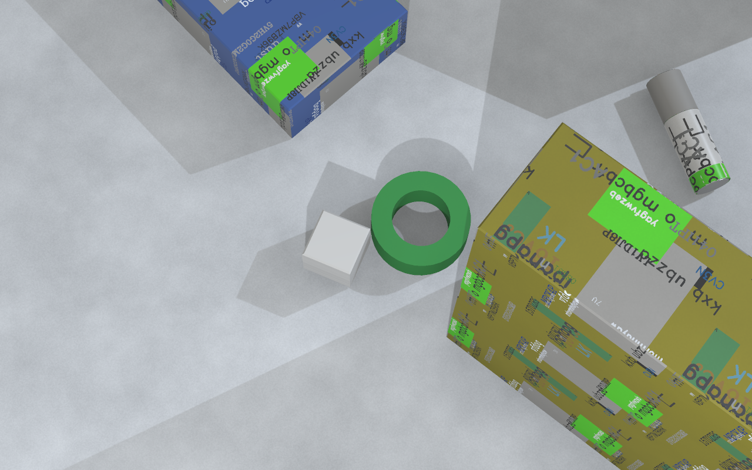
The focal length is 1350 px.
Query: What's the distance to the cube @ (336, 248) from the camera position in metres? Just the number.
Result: 0.72
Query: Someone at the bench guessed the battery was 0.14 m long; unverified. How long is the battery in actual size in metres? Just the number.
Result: 0.072
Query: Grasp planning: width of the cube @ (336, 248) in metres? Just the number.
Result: 0.03
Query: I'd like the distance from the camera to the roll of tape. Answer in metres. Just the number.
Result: 0.743
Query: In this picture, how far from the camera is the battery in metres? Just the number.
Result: 0.751
